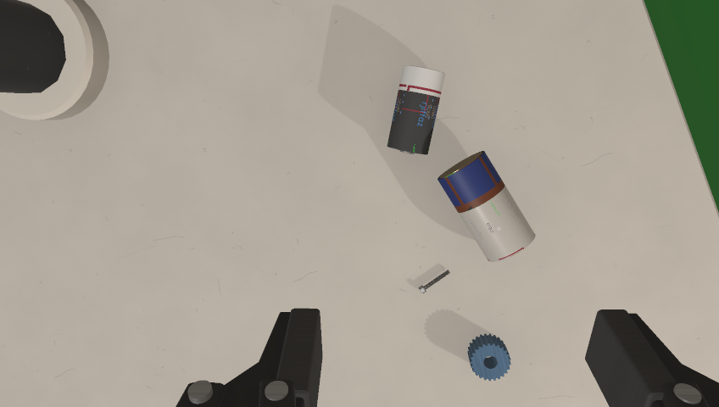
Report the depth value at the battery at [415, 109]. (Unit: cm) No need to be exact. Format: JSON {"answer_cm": 30}
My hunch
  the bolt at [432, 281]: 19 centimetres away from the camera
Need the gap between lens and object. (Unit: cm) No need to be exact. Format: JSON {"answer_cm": 33}
